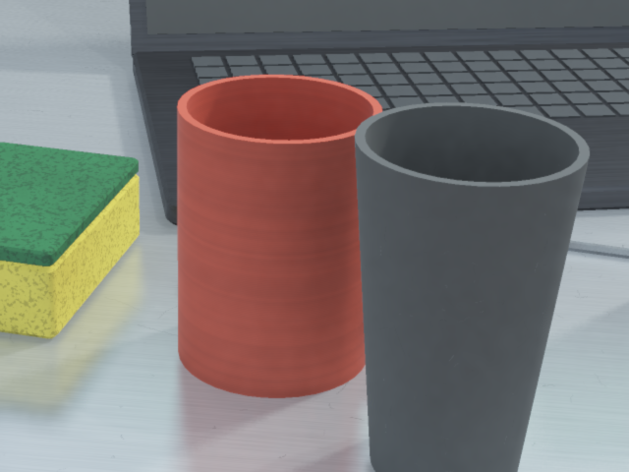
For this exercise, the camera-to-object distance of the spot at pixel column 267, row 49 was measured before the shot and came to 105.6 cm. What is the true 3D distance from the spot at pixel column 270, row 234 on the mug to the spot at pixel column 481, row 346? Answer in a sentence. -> I get 11.5 cm.
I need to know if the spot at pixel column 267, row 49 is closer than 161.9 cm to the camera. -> yep
